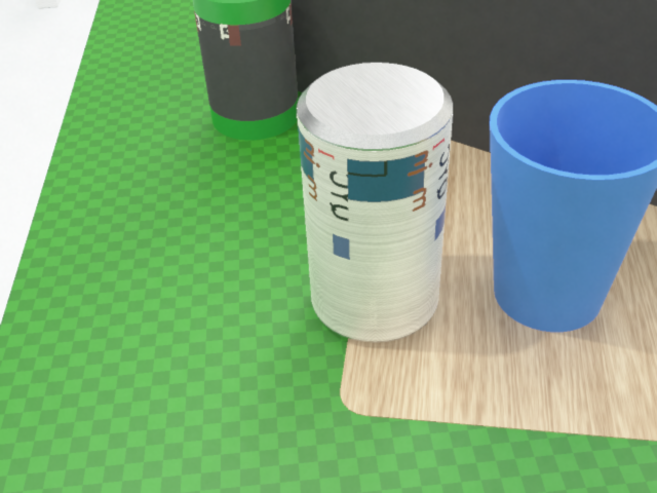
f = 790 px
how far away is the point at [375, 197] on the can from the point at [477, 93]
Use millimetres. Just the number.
192
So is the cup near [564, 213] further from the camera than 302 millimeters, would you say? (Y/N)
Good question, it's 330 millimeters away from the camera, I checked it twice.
Y.
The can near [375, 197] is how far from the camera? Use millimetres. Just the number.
325
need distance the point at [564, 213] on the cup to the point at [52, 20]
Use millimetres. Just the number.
2552
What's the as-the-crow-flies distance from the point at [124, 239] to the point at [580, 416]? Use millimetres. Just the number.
266
